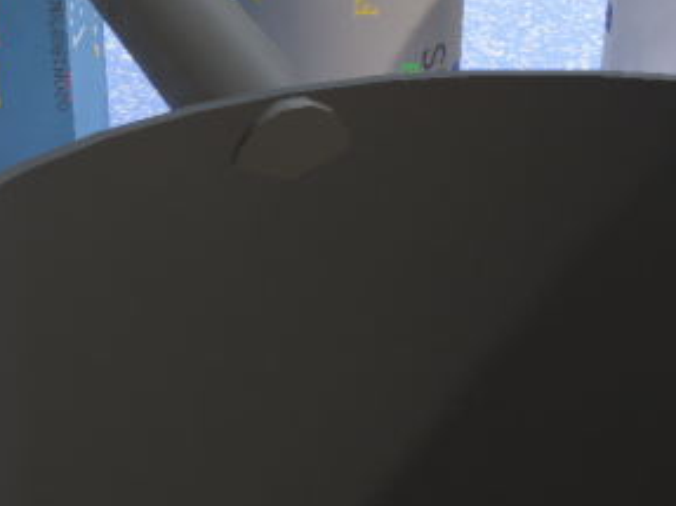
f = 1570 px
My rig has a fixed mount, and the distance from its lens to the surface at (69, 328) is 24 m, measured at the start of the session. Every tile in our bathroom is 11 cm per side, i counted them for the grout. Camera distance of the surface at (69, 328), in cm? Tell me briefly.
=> Roughly 24.3 cm. The 24 m figure must have the wrong number or unit.
